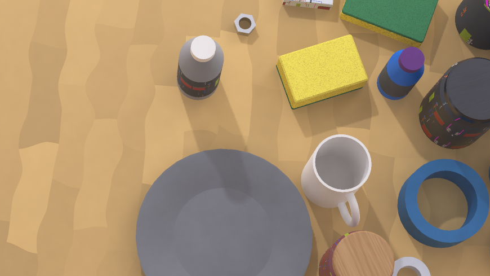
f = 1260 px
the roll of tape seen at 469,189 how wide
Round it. 0.1 m
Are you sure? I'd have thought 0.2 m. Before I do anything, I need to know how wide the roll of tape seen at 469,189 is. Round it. 0.1 m
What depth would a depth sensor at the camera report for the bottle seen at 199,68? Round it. 1.5 m
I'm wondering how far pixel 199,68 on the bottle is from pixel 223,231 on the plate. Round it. 0.2 m
